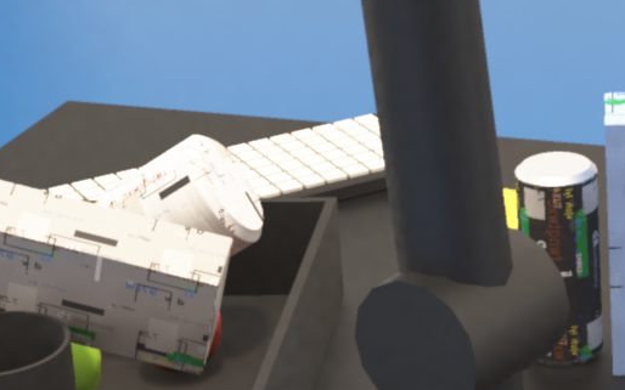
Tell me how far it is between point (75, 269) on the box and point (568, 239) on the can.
0.32 m
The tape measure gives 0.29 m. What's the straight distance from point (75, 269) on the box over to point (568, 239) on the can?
0.29 m
